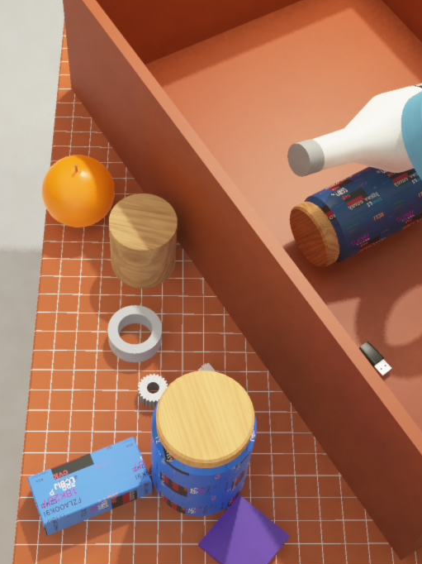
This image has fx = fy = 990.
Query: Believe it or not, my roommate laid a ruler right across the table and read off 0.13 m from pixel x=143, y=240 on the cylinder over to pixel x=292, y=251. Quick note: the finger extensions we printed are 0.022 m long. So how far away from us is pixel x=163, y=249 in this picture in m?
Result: 0.721 metres
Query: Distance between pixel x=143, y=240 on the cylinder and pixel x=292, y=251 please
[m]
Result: 0.13 metres
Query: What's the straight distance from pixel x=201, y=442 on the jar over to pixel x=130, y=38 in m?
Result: 0.389 metres
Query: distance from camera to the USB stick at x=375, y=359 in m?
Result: 0.727 metres
